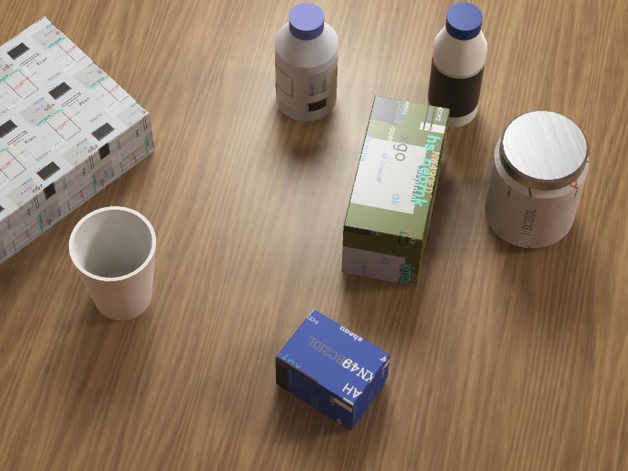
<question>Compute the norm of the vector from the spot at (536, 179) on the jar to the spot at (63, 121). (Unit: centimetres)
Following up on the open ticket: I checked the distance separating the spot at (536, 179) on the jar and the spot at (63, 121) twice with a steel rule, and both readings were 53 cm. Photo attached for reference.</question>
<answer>53 cm.</answer>
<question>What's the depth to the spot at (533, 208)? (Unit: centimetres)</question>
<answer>167 cm.</answer>
